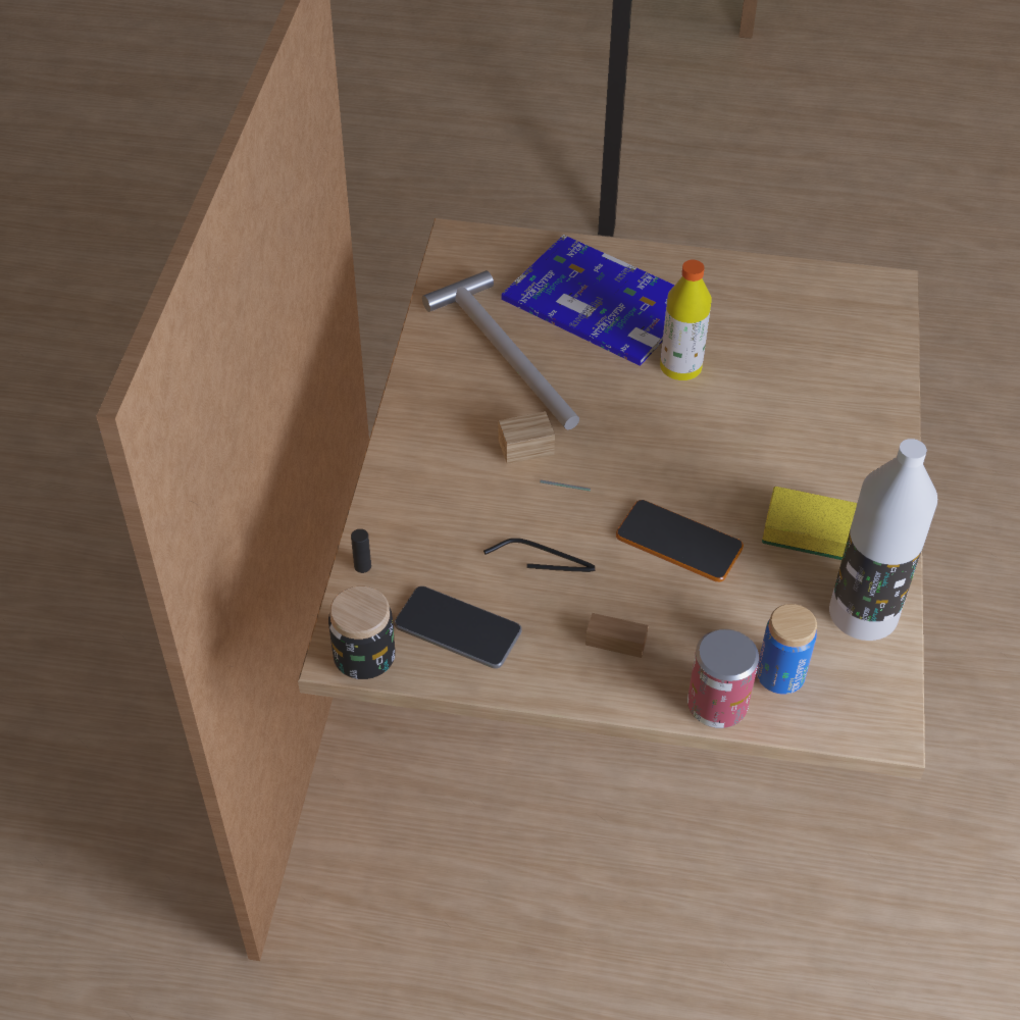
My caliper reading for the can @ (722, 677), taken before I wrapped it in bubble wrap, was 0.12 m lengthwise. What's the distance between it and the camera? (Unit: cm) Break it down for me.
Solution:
Physical span = 12.0 cm (from the question)
Opposite edges: (712, 726), (732, 629)
Span in pixels = sqrt((732 - 712)**2 + (726 - 629)**2) = 99 px
Focal length ~ 1570 px
Distance from the camera = focal length * physical span / span in pixels = 1570 * 12.0 / 99 = 190.3 cm
